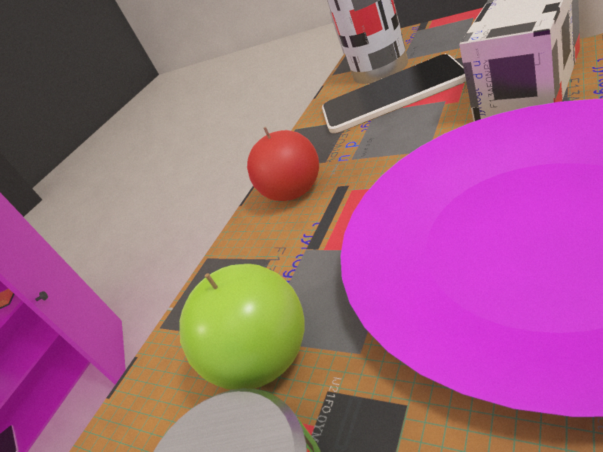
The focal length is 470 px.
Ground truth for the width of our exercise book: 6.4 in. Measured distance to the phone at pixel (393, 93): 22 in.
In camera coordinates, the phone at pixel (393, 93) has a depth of 22 in.
